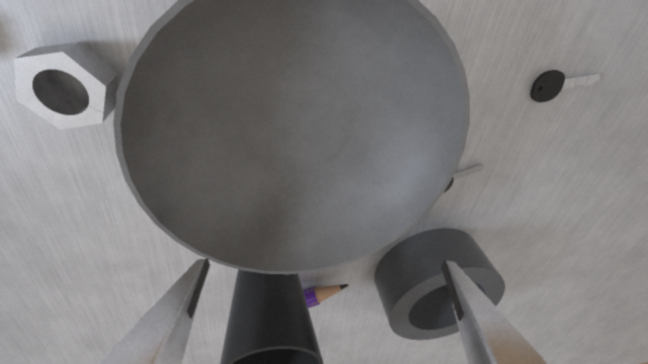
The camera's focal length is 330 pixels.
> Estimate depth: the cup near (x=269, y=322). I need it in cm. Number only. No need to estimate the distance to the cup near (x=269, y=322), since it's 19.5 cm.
19.5
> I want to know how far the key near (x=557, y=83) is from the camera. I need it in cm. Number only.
21
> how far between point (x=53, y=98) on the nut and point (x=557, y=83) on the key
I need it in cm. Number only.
28.4
